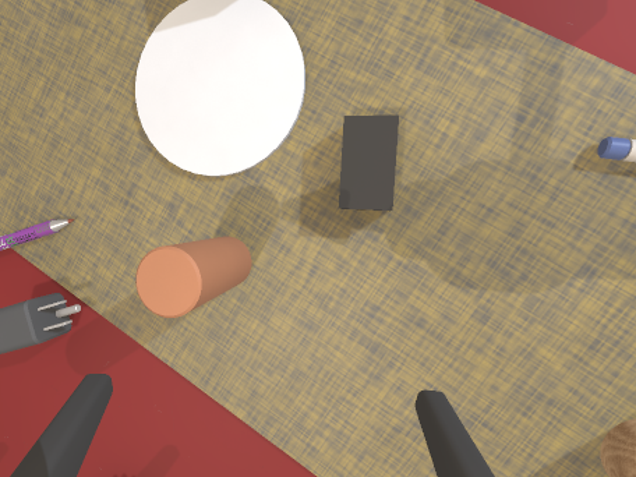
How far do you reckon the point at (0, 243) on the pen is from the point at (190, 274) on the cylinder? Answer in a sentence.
It comes to 179 mm.

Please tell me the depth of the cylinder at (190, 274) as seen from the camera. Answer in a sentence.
I'd estimate 151 mm.

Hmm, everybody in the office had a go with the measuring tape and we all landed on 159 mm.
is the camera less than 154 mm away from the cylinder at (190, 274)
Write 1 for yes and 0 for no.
0

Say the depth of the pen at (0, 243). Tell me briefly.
Depth: 246 mm.

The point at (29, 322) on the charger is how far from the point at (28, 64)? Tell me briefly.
Straight line: 175 mm.

